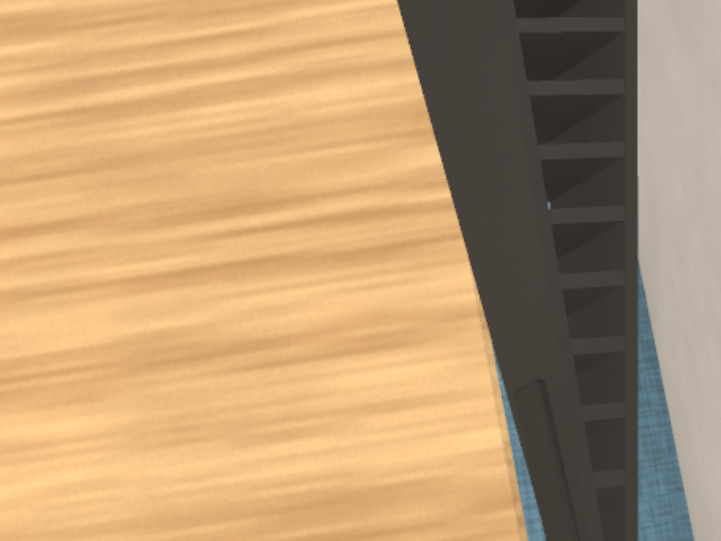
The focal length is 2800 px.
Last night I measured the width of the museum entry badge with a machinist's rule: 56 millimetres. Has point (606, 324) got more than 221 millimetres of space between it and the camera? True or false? true
